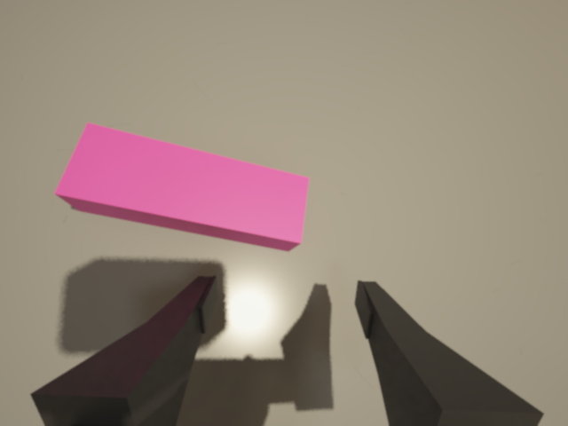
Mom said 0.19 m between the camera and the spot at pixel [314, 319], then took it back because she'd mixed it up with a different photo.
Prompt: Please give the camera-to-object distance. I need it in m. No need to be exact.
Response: 0.15 m

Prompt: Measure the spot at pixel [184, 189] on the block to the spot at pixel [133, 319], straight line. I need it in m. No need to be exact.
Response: 0.07 m

